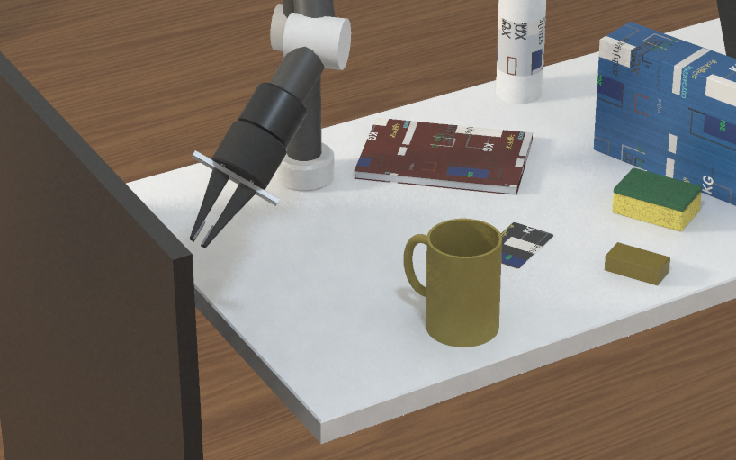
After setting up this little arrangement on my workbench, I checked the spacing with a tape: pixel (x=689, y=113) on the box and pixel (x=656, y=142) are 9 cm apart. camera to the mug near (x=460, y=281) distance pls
293 cm
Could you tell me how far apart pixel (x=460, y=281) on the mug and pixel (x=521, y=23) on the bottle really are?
71 cm
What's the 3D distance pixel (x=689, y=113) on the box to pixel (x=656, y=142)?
9 cm
